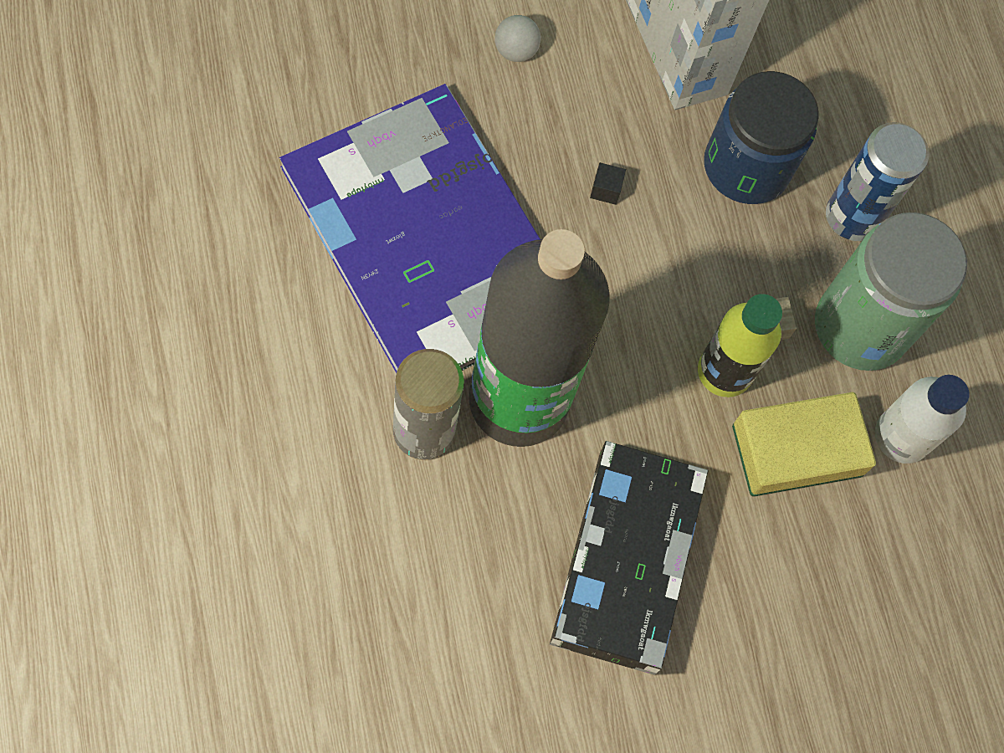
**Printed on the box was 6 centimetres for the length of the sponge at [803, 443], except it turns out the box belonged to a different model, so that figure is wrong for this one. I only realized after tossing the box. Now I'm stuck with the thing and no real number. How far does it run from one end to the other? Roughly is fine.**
about 11 centimetres

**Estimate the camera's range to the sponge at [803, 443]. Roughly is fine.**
about 129 centimetres

